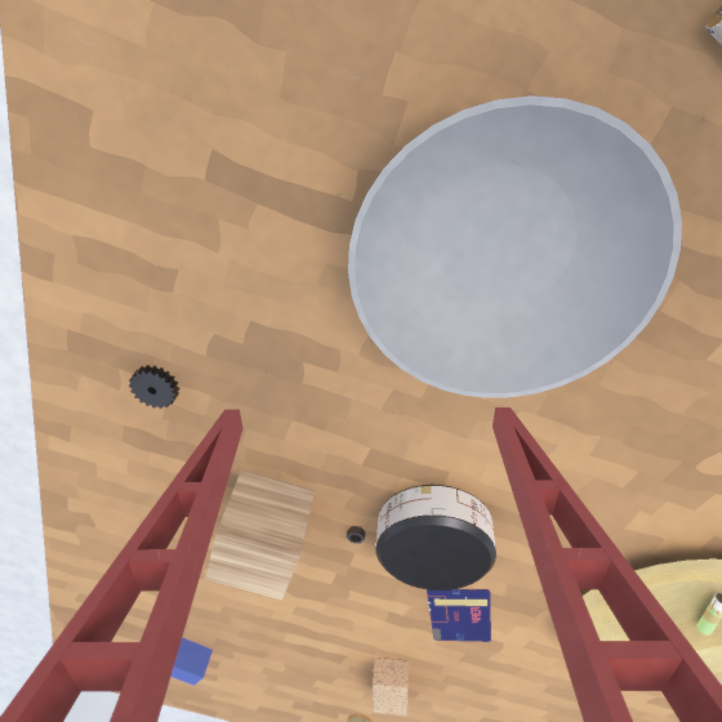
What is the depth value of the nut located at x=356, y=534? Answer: Roughly 39.5 cm.
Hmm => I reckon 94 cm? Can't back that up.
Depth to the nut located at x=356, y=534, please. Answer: Roughly 39.5 cm.
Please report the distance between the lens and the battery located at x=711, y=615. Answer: Roughly 39.8 cm.
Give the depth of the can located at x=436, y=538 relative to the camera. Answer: Roughly 34.2 cm.
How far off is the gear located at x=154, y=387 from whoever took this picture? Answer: Roughly 32.8 cm.
